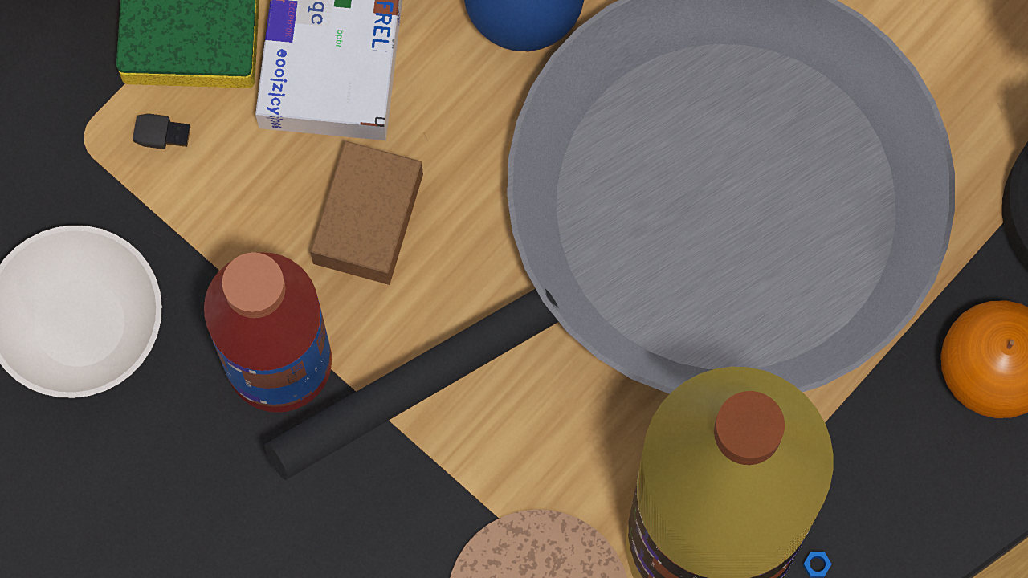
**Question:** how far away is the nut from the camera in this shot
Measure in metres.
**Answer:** 1.65 metres.

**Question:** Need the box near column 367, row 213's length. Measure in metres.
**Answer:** 0.07 metres.

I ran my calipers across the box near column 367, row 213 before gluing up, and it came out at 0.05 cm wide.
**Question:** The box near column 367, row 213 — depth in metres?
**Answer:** 1.68 metres.

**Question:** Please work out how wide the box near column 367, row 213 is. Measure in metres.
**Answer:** That 0.05 cm doesn't fit this picture. I'd estimate 0.05 metres.

